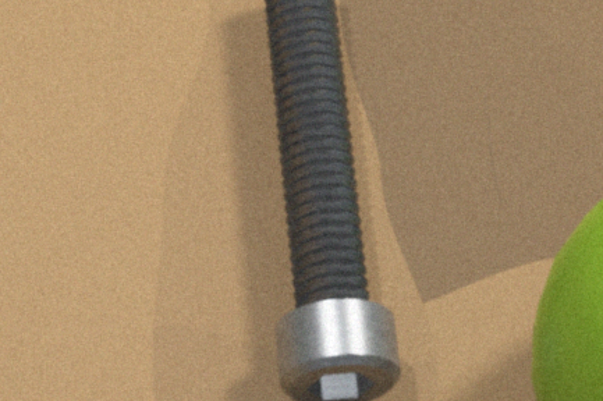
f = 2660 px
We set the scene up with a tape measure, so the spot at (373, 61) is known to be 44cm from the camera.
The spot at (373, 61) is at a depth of 44cm.
